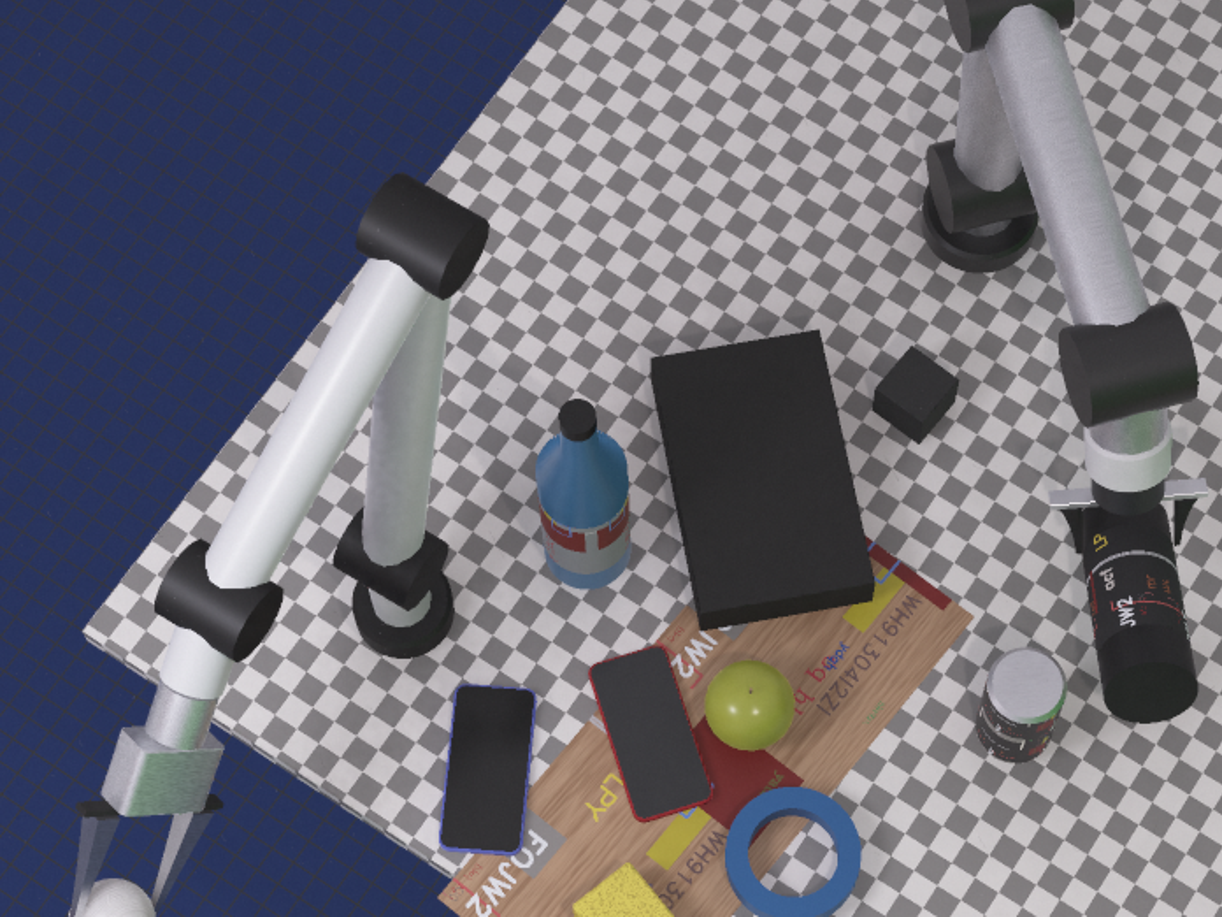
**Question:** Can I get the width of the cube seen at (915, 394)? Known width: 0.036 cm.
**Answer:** About 6 cm, going by the photo. Is 0.036 cm a typo?

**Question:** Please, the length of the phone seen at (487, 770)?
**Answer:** 14 cm

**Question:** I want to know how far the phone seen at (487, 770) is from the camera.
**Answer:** 270 cm

